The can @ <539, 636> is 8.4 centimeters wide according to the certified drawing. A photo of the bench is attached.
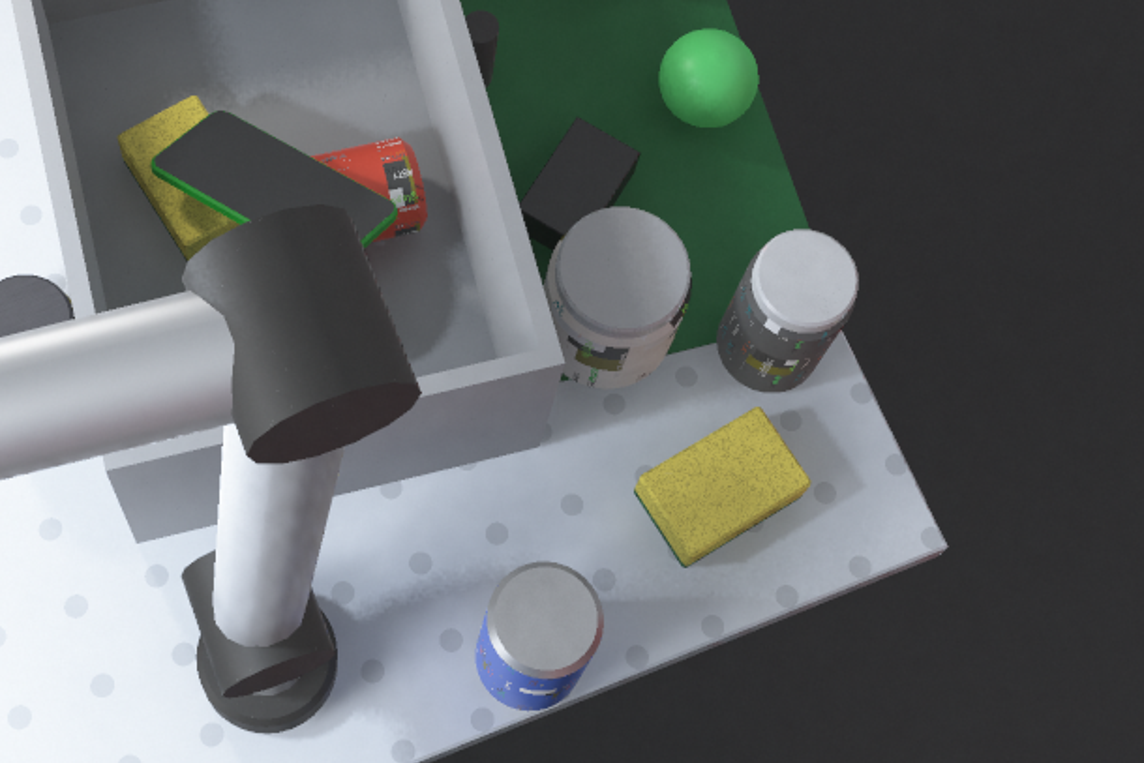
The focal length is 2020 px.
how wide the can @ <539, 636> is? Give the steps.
Physical size = 8.4 cm (your figure)
There's nothing to calculate: the width is 8.4 cm.
